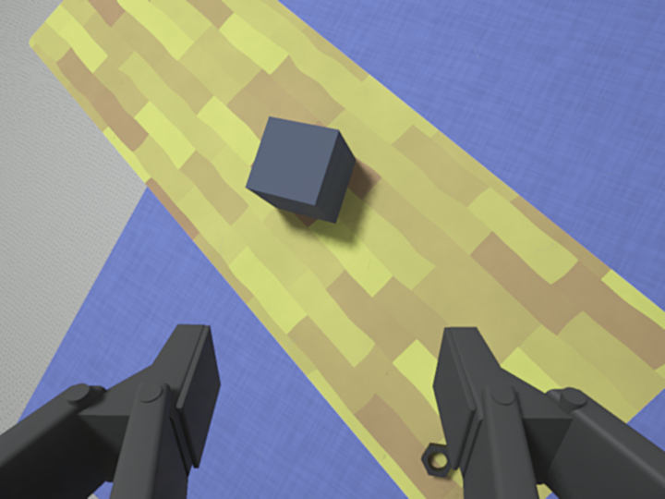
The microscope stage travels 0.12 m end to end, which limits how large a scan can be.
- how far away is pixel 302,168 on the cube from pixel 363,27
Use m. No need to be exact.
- about 0.16 m
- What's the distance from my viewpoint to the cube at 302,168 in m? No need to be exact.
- about 0.31 m
